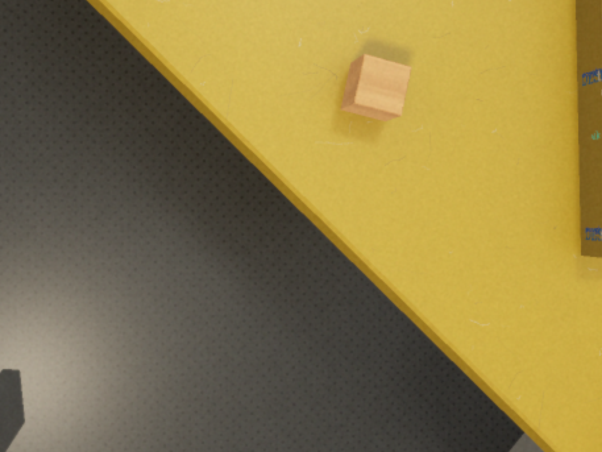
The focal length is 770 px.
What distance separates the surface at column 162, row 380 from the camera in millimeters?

1076mm

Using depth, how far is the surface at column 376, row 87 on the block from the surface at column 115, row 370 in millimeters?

811mm

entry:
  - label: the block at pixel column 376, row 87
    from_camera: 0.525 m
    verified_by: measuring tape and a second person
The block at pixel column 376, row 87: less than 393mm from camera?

no

